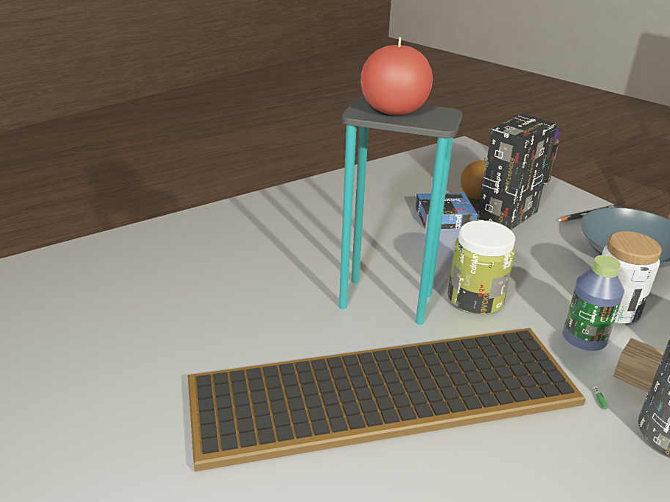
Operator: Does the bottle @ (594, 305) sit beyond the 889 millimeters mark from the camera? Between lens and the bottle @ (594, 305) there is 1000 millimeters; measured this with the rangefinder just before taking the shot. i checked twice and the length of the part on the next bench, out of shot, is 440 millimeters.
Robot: yes
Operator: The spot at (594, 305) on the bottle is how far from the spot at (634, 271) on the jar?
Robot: roughly 106 millimeters
